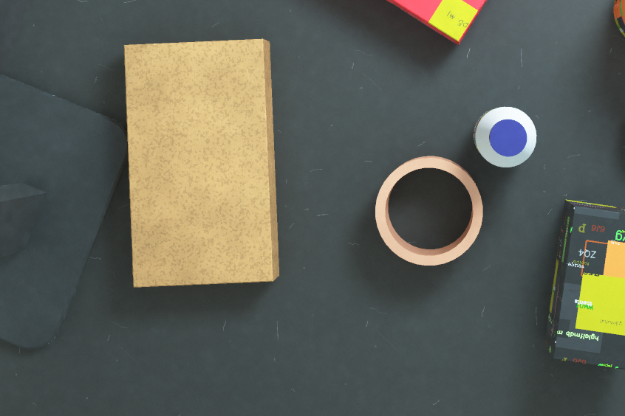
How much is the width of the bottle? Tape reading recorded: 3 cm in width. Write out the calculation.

Real span ≈ 3.0 cm (your figure)
Answer: 3.0 cm
